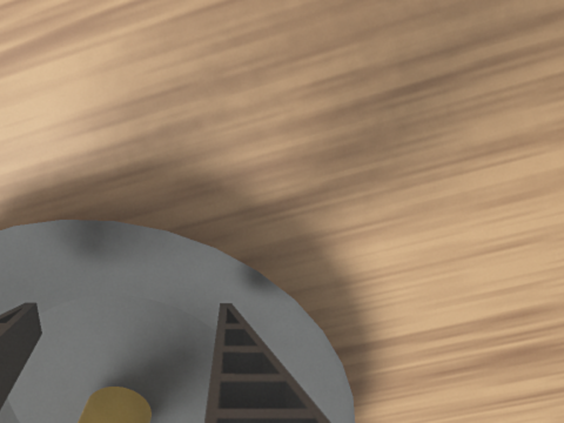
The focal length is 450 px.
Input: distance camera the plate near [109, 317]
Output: 18.9 cm.
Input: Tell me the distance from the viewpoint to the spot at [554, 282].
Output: 19.5 cm.
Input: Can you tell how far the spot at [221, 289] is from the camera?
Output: 17.2 cm.
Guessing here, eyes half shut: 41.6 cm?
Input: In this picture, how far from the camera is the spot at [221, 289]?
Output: 17.2 cm.
